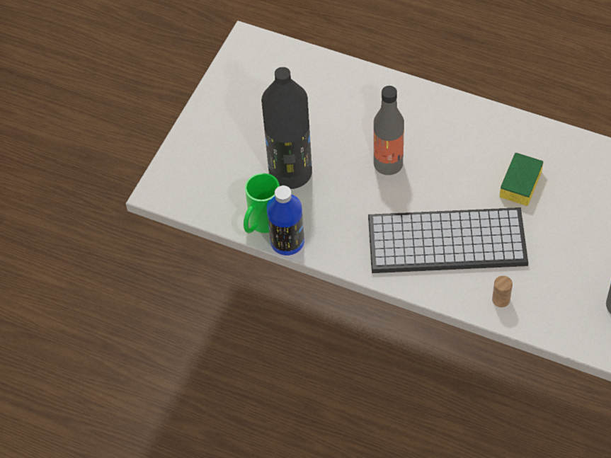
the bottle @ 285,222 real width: 0.06 metres
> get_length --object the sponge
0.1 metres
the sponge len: 0.1 metres
